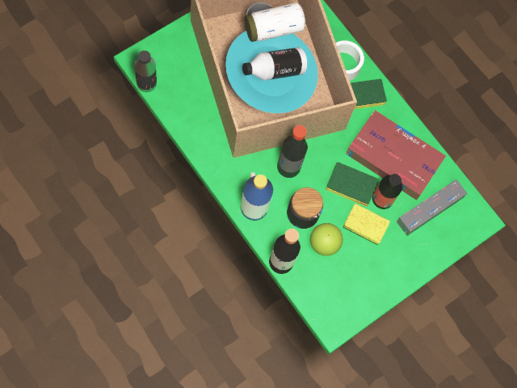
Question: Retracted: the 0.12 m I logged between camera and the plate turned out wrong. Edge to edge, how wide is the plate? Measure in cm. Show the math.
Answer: Distance from the camera ≈ 234.4 cm
Opposite edges: (226, 70), (318, 75)
Size in the image = √((318 − 226)² + (75 − 70)²) = 92 px
Focal length ≈ 930 px
True size = distance from the camera × size in the image / focal length = 234.4 × 92 / 930 = 23.2 cm
